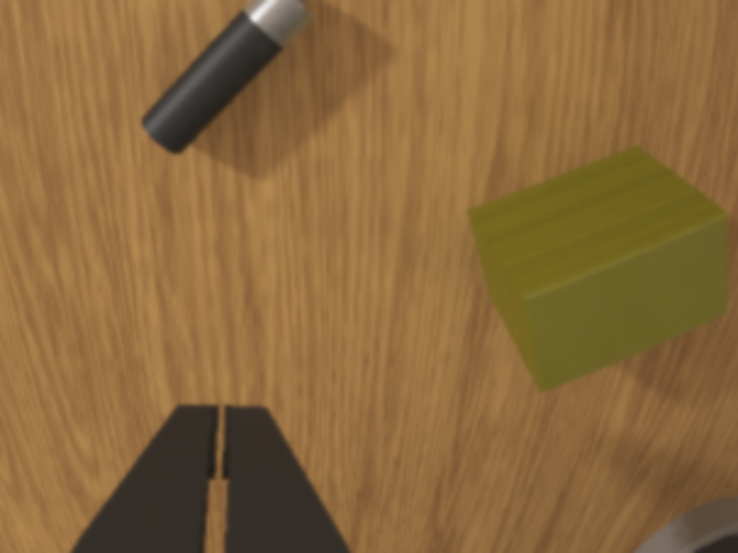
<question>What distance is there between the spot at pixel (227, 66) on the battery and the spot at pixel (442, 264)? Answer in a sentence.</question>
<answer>The direct distance between the spot at pixel (227, 66) on the battery and the spot at pixel (442, 264) works out to 8.9 centimeters.</answer>
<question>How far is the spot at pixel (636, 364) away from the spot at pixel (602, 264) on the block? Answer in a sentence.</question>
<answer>The spot at pixel (602, 264) on the block and the spot at pixel (636, 364) are 10.4 centimeters apart.</answer>
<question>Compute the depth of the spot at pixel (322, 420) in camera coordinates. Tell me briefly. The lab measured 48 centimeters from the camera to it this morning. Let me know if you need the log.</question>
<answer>The depth of the spot at pixel (322, 420) is 48 centimeters.</answer>
